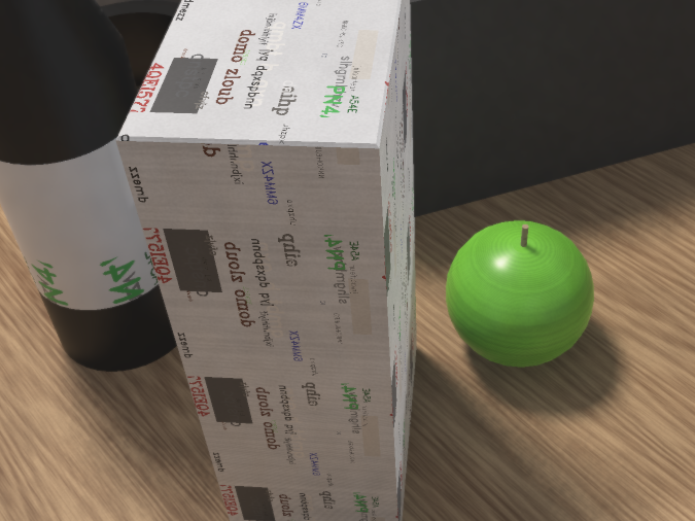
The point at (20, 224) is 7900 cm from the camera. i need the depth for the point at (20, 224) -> I think there's been a mix-up: it looks like 35.4 cm, not 7900 cm.
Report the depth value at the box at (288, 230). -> roughly 23.2 cm
